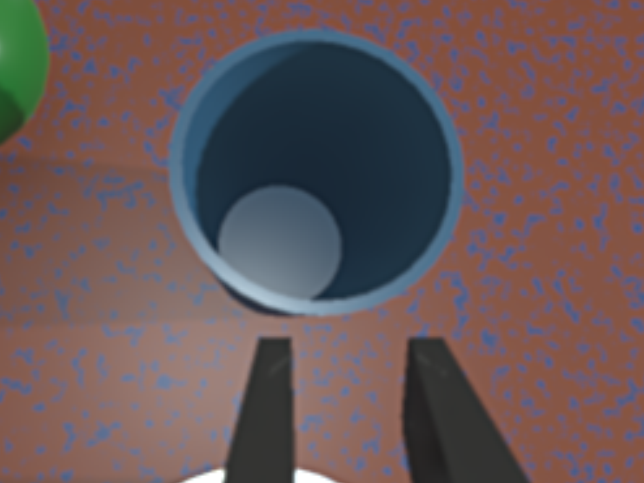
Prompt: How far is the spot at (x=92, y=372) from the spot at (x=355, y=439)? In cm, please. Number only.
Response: 9

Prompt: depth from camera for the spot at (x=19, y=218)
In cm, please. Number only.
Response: 26.5

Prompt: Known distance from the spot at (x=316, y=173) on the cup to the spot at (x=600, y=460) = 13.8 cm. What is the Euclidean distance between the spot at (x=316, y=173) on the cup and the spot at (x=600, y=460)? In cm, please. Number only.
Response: 13.8

